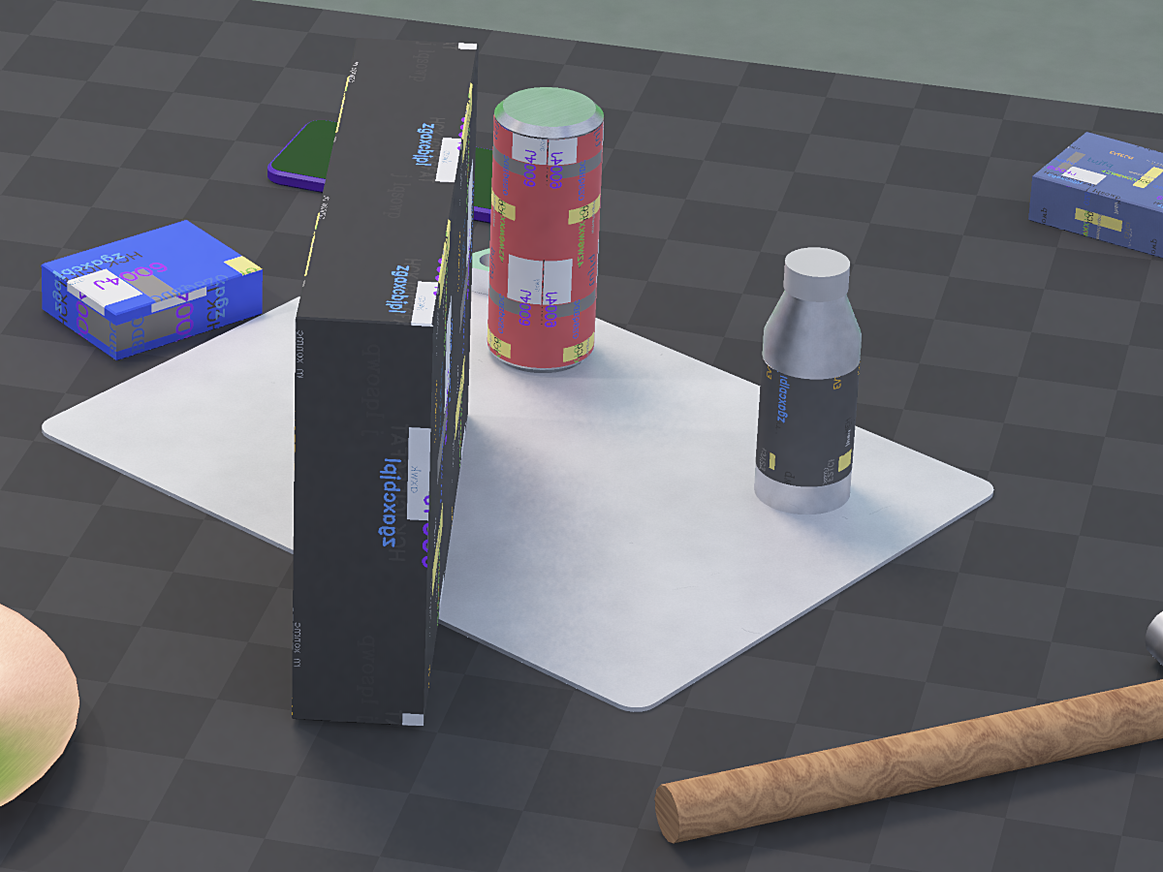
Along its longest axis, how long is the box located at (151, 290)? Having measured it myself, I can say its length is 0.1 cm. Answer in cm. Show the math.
0.1 cm can't be right, so I'll go by the picture.
Depth ≈ 239.2 cm
Edges: (57, 319), (249, 260)
Span in the image = √((249 - 57)² + (319 - 260)²) = 201 px
Focal length ≈ 4790 px
True span = depth × span in the image / focal length = 239.2 × 201 / 4790 = 10.0 cm
